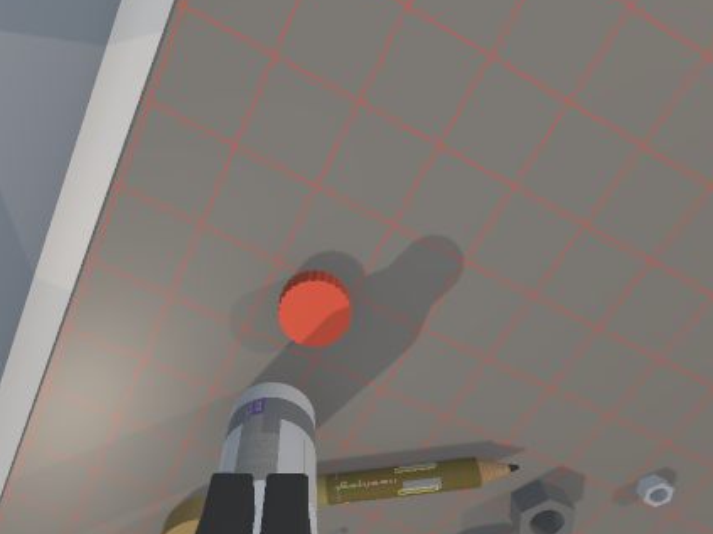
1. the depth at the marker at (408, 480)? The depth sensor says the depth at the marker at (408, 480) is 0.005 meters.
That 0.005 meters doesn't fit this picture. I'd estimate 0.302 meters.
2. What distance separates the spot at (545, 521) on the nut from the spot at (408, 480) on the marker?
0.099 meters.
